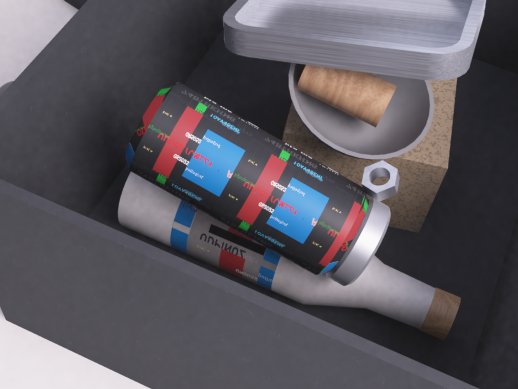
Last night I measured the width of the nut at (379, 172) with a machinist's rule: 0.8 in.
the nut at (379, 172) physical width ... 0.8 in
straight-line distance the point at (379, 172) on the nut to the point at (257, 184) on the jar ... 2.8 in
